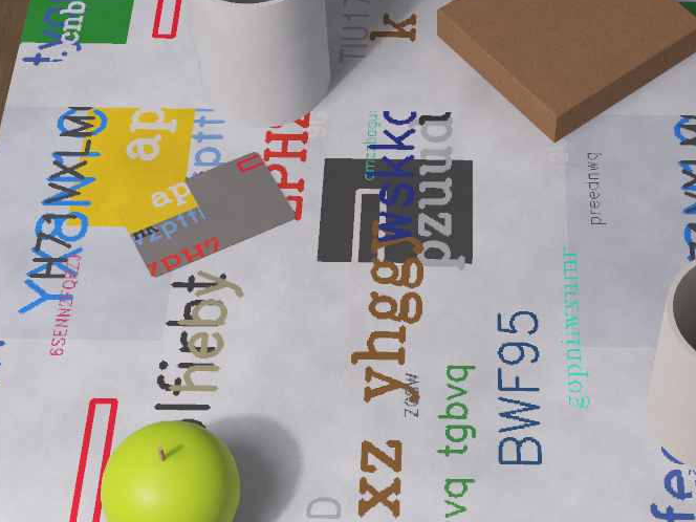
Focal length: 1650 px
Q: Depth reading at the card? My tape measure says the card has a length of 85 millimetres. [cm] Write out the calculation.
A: True size ≈ 8.5 cm (given)
Edge pixels: (134, 243), (275, 183)
Size in pixels = √((275 - 134)² + (243 - 183)²) = 153 px
Depth = focal length · true size / size in pixels = 1650 · 8.5 / 153 = 91.7 cm
